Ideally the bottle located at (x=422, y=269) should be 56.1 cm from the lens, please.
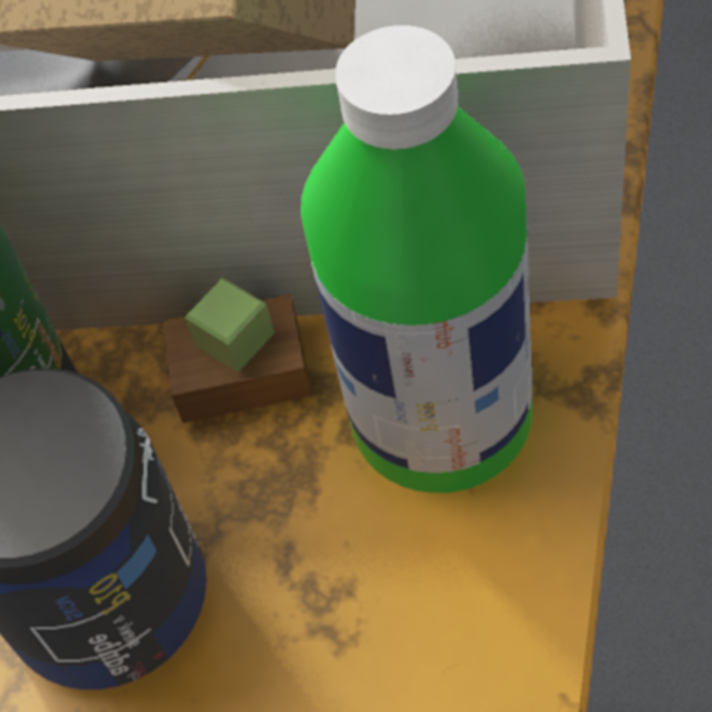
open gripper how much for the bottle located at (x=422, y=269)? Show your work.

Depth ≈ 40.7 cm
Edge pixels: (312, 263), (527, 255)
Size in the image = √((527 − 312)² + (263 − 255)²) = 215 px
Focal length ≈ 1450 px
Actual size = depth × size in the image / focal length = 40.7 × 215 / 1450 = 6.0 cm
